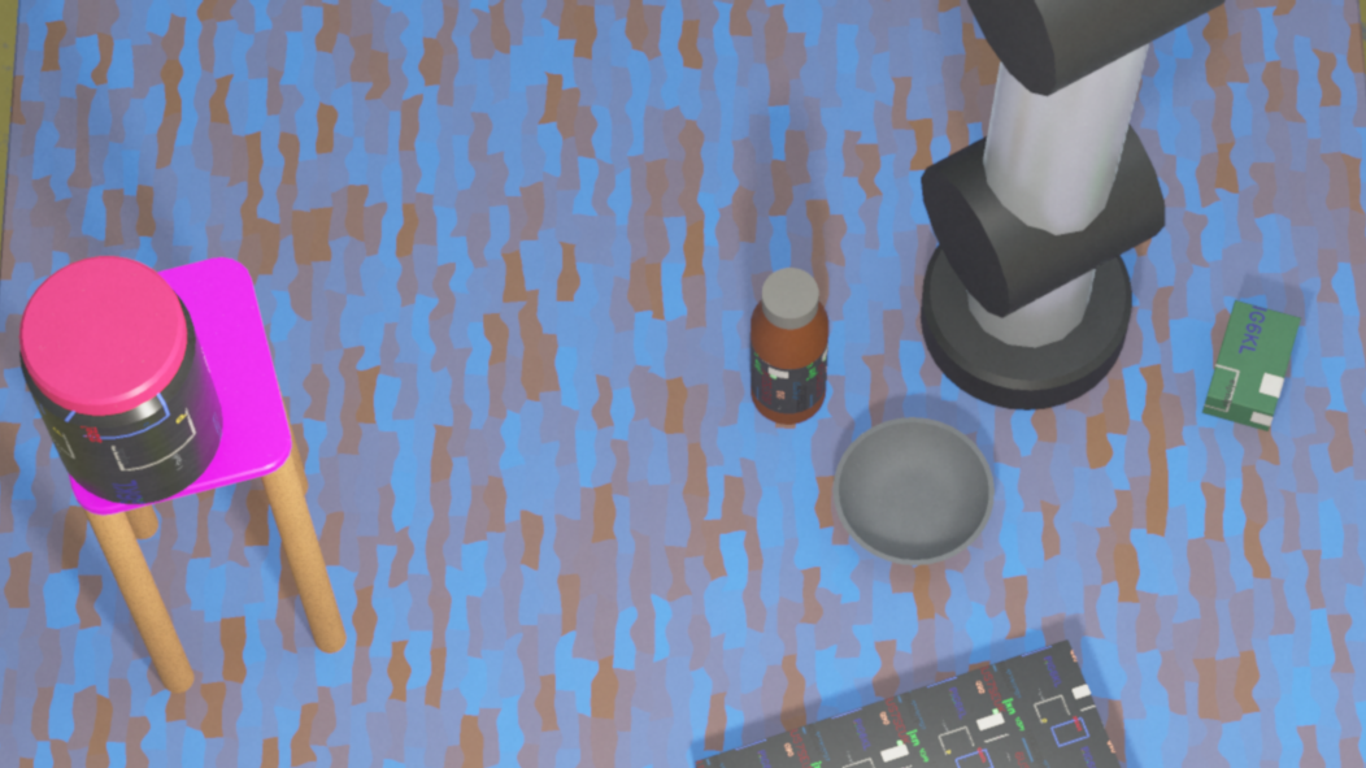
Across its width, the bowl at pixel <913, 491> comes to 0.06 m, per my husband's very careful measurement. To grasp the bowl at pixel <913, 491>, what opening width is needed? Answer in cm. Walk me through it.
Real size = 6.0 cm (your figure)
There's nothing to calculate: the width is 6.0 cm.
